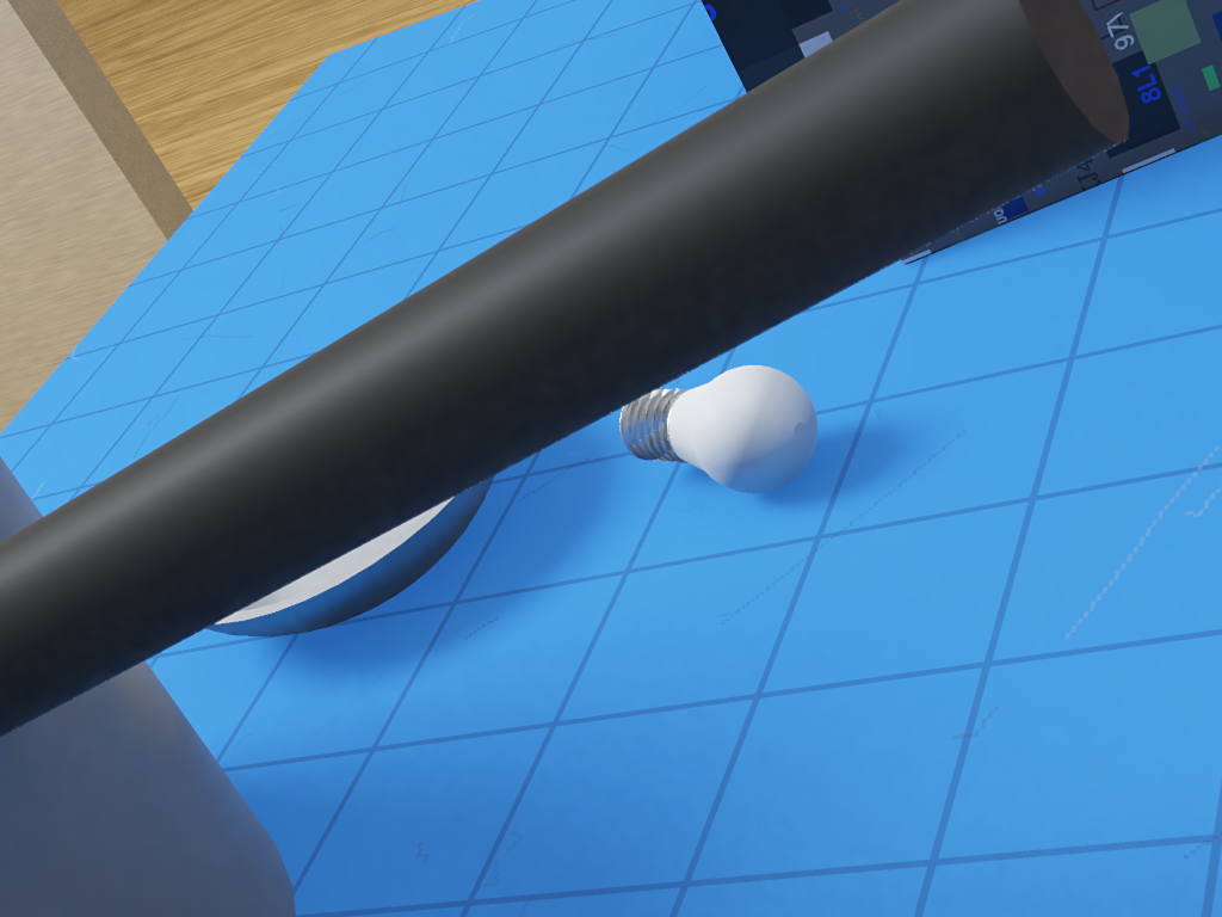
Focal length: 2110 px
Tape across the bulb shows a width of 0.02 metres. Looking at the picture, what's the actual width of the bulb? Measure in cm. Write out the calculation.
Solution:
Physical span ≈ 2.0 cm (your figure)
There's nothing to calculate: the width is 2.0 cm.
